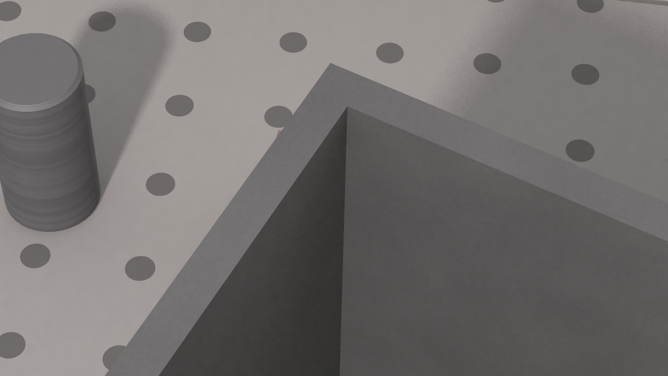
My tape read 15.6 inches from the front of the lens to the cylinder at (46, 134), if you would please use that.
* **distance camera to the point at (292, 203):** 11 inches
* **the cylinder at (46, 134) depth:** 15.6 inches
